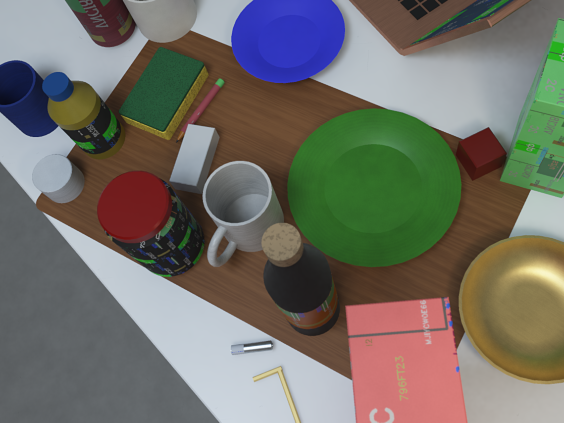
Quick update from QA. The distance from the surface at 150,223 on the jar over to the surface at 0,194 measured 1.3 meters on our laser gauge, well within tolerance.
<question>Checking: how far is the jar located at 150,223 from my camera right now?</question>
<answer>Around 0.559 meters</answer>
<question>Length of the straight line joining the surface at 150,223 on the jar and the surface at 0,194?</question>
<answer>1.3 meters</answer>
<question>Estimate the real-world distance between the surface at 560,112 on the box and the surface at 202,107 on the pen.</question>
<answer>Around 0.387 meters</answer>
